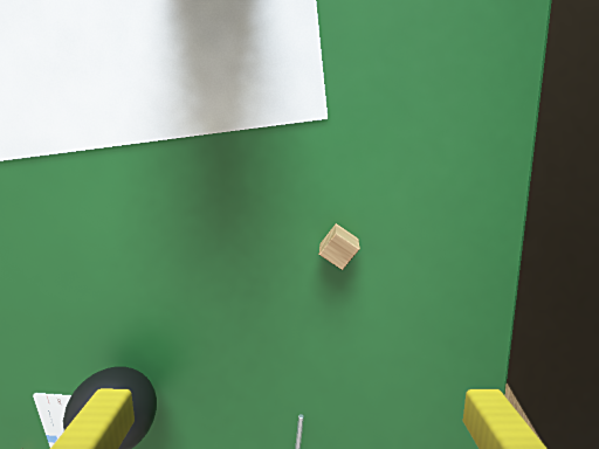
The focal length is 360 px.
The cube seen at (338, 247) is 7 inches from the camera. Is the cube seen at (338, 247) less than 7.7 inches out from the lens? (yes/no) yes
